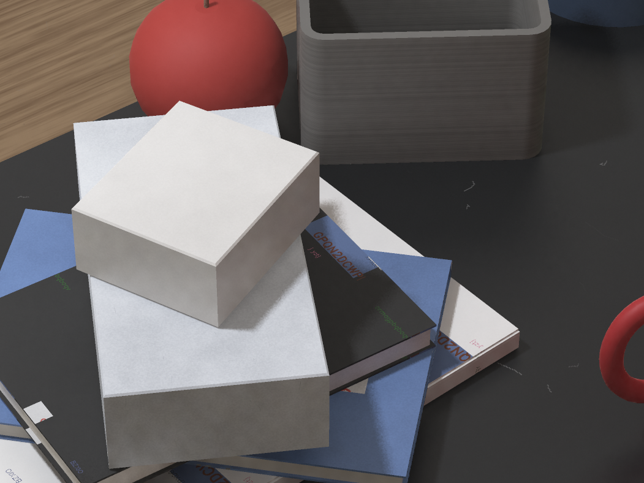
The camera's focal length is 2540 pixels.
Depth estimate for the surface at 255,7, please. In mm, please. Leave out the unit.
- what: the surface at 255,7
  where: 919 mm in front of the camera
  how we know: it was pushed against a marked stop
919
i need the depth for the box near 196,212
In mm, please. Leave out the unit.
779
